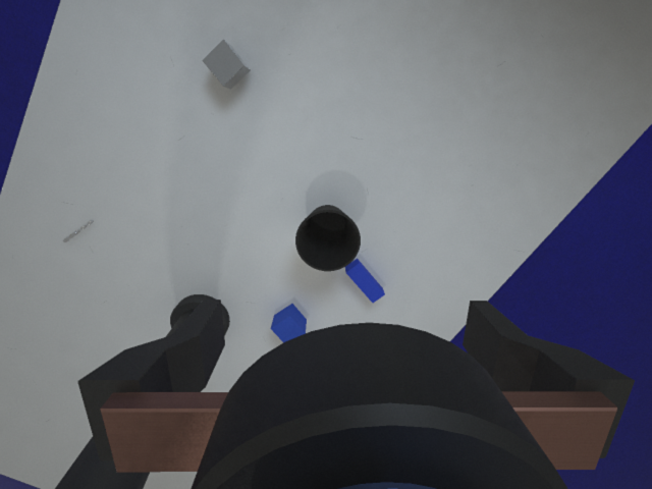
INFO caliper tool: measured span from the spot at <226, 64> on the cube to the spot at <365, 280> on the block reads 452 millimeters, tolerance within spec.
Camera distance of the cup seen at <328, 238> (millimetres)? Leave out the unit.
657
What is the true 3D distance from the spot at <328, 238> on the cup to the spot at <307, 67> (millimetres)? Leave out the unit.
309
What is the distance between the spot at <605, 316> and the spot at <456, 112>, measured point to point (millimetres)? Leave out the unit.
2014
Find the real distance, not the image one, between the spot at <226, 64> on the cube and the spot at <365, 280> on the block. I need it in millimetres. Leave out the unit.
452
